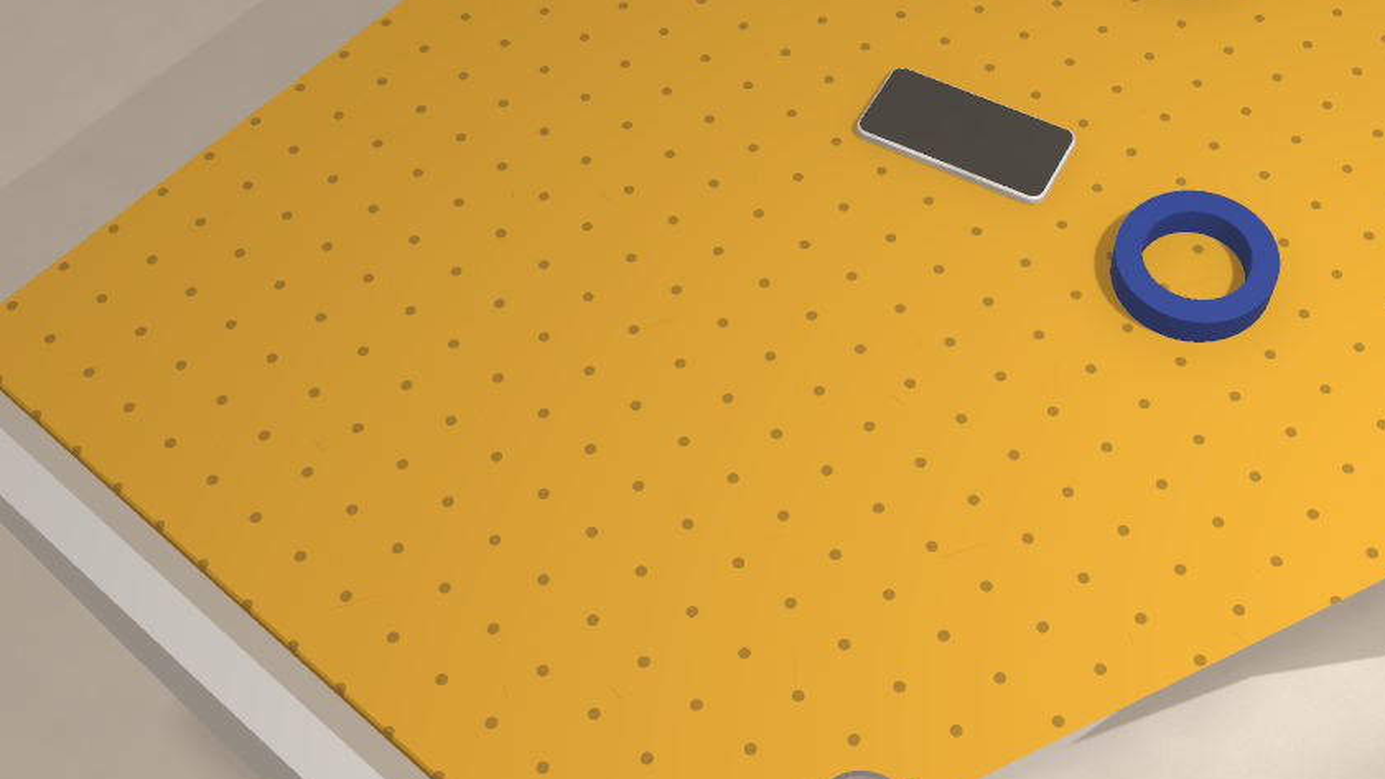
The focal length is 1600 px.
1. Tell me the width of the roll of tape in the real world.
0.11 m.
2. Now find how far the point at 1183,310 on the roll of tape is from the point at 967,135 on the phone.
0.218 m.
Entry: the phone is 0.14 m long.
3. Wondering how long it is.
0.14 m.
